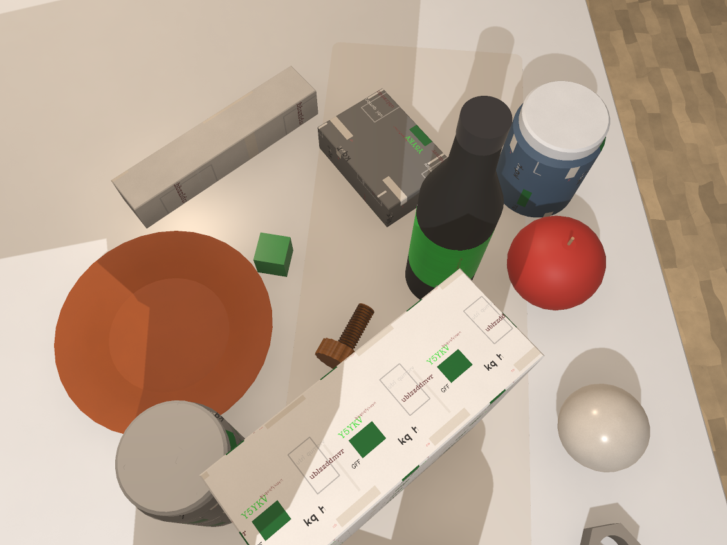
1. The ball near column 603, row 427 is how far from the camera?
About 0.461 meters.
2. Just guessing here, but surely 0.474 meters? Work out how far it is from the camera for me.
About 0.461 meters.
